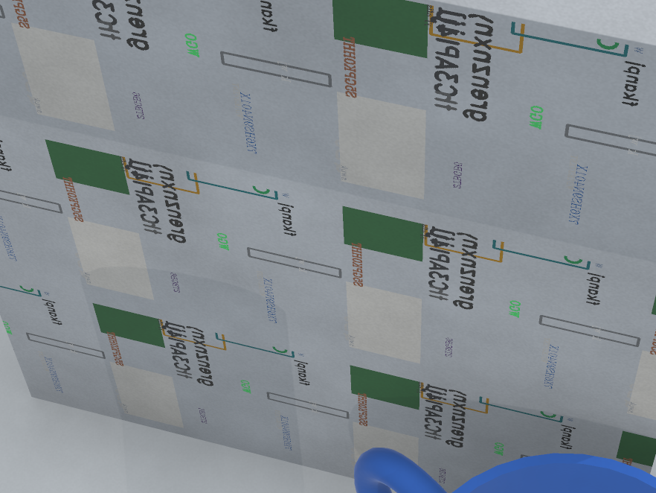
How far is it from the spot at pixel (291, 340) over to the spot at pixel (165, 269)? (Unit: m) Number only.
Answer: 0.042
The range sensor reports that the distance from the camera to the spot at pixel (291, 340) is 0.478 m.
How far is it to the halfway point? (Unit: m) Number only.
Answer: 0.239
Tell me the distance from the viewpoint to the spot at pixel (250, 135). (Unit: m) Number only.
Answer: 0.4
